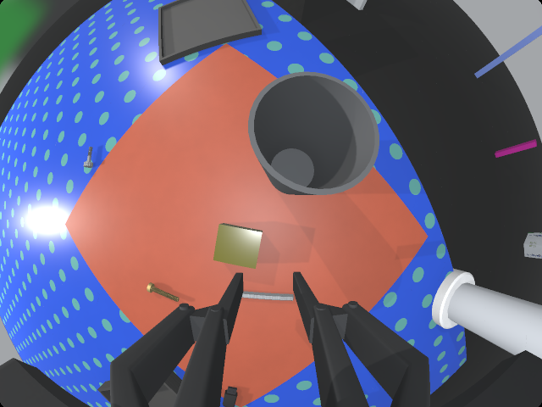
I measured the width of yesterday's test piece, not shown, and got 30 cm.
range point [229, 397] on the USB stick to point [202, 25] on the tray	52 cm
